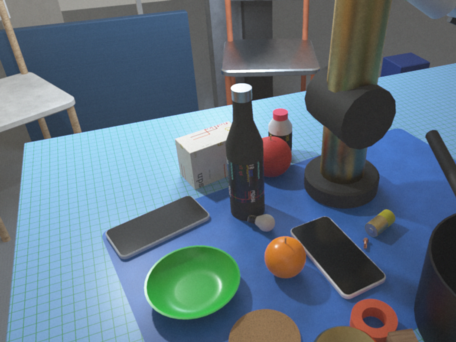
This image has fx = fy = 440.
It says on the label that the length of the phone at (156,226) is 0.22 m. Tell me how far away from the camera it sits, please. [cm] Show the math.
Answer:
True span = 22.0 cm, as given
Opposite edges: (112, 246), (201, 206)
Apparent span = √((201 − 112)² + (246 − 206)²) = 98 px
Distance from the camera = focal length × true span / apparent span = 440 × 22.0 / 98 = 98.8 cm
